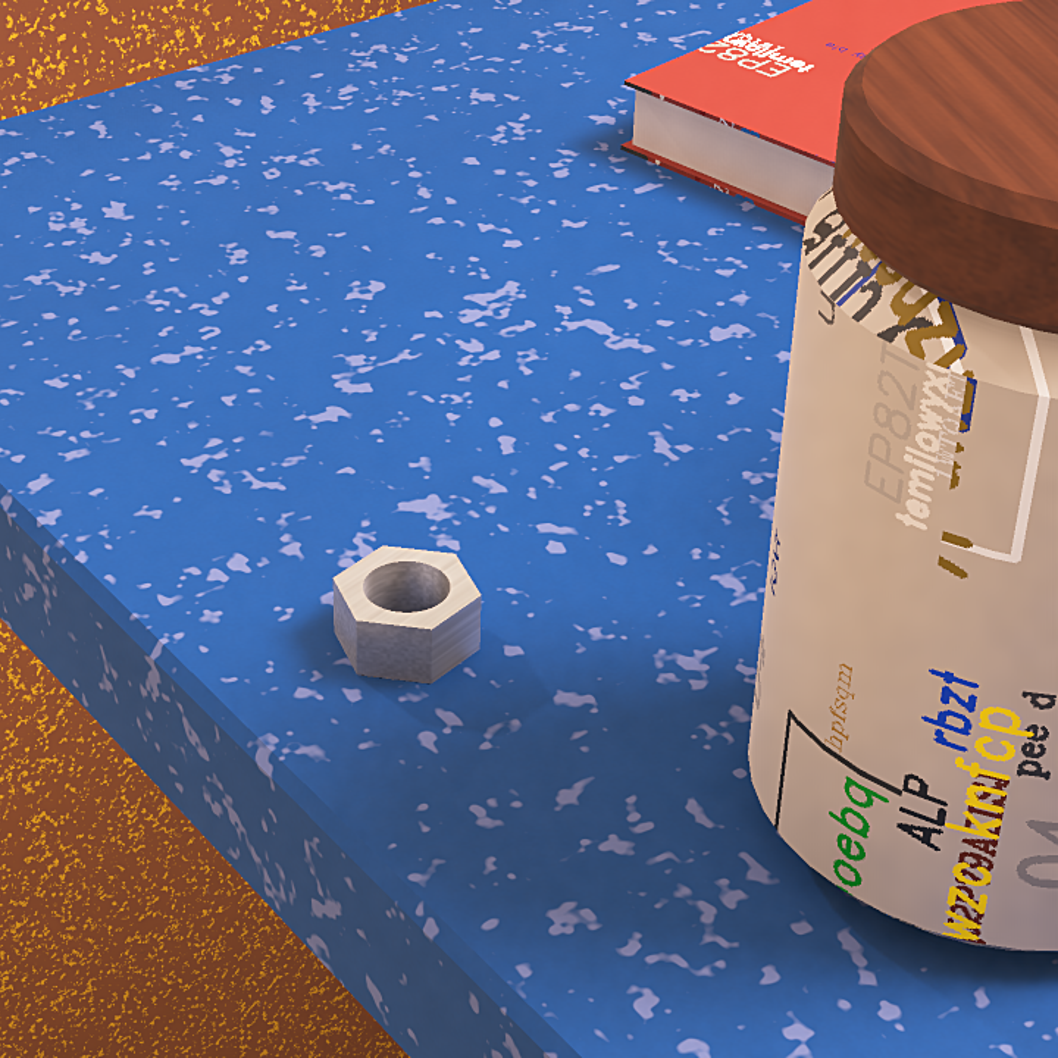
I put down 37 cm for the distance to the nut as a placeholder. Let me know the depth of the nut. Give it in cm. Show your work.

True size ≈ 2.1 cm
Edges: (334, 614), (479, 614)
Size in pixels = 479 − 334 = 145 px
Focal length ≈ 2370 px
Distance = focal length × true size ÷ size in pixels = 2370 × 2.1 ÷ 145 = 34.3 cm
